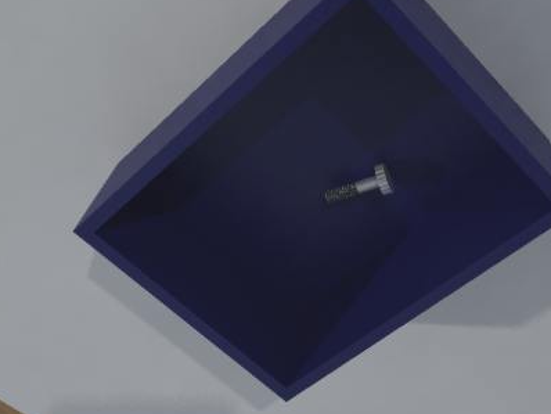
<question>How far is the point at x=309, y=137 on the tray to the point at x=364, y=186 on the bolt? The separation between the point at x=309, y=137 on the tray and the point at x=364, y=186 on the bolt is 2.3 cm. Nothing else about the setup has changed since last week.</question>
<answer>2.3 cm</answer>
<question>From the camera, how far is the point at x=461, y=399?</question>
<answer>approx. 28.1 cm</answer>
